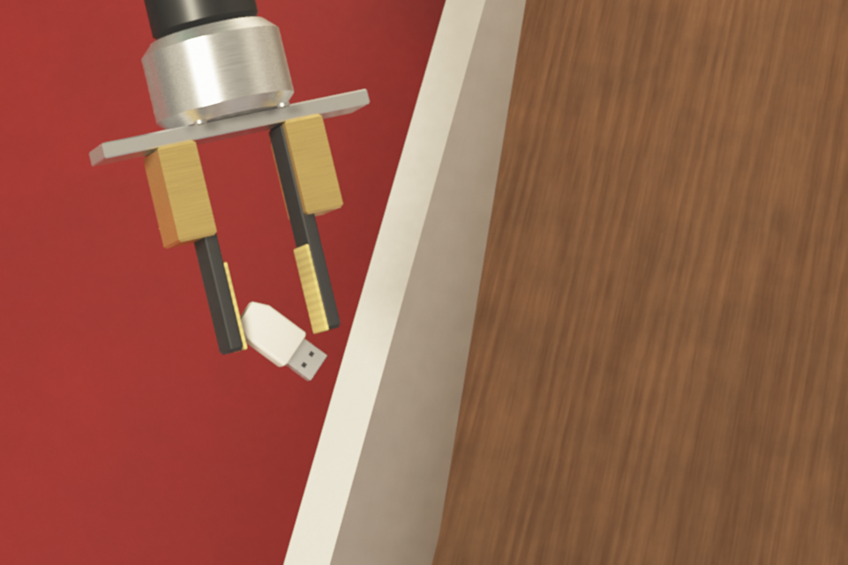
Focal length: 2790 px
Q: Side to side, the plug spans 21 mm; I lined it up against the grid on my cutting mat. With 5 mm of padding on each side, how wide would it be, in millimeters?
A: 31 mm
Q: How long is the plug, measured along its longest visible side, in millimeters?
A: roughly 46 mm
